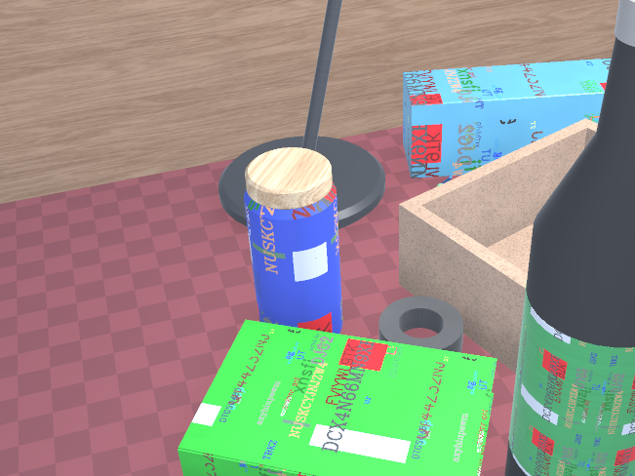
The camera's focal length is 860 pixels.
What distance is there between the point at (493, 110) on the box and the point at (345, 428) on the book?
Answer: 36 cm
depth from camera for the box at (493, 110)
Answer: 76.2 cm
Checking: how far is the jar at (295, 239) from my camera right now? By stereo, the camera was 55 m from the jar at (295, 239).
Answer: I think there's been a mix-up: it looks like 55.4 cm, not 55 m.
